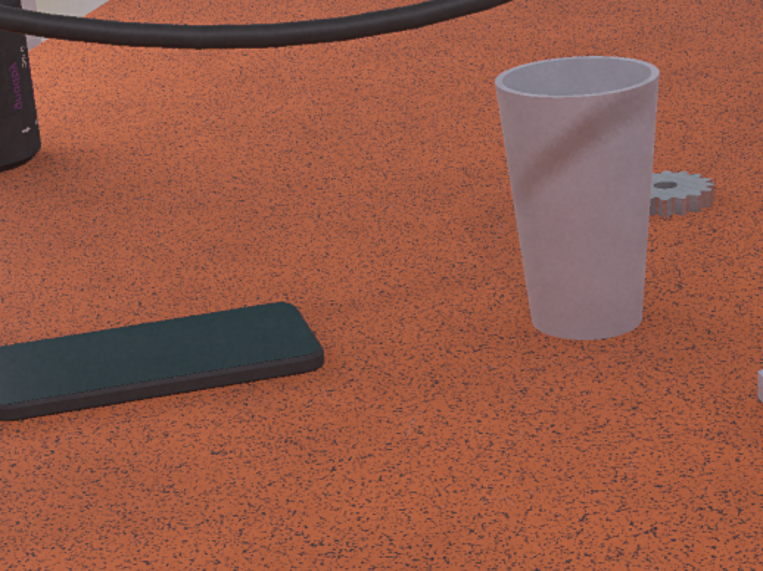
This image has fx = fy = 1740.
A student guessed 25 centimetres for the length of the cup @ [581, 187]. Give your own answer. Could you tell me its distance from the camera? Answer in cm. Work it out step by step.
True span ≈ 12.4 cm
Endpoints: (577, 58), (577, 339)
Span in pixels = 339 − 58 = 281 px
Distance = focal length × true span ÷ span in pixels = 1740 × 12.4 ÷ 281 = 76.8 cm
